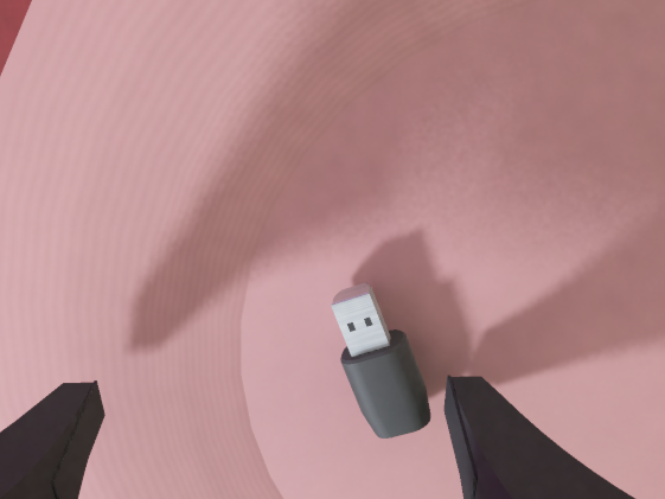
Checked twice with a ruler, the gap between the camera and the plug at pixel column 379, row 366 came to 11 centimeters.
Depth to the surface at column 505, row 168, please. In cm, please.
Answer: Depth: 10.7 cm.
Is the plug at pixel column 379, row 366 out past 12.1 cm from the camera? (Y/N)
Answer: N
